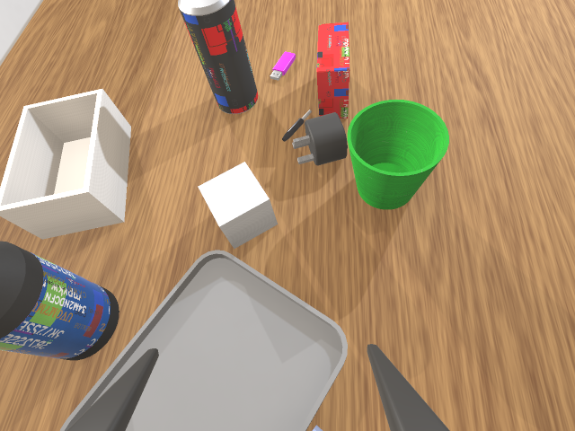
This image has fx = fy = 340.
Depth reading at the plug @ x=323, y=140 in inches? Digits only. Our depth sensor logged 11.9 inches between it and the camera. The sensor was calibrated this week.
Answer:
11.9
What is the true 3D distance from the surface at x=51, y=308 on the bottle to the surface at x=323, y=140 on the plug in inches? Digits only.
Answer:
9.3
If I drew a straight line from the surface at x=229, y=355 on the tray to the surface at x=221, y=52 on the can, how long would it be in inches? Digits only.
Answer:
10.1
